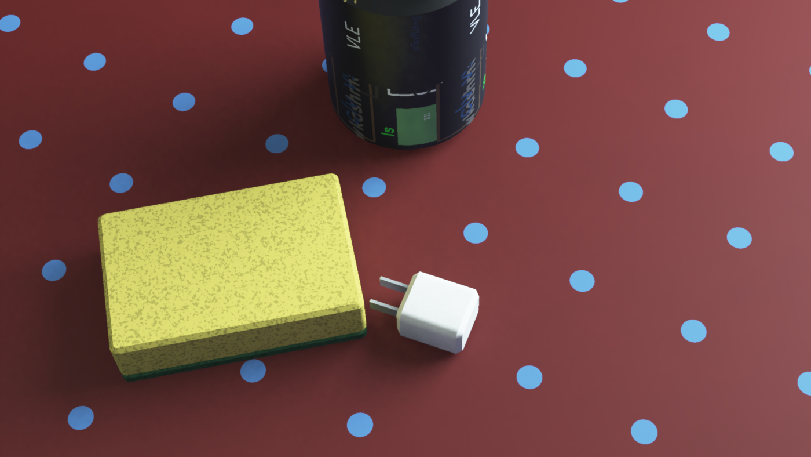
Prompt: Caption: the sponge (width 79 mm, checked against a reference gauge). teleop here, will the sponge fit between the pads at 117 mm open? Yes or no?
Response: Yes.

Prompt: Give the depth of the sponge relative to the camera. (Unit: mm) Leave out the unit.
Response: 622

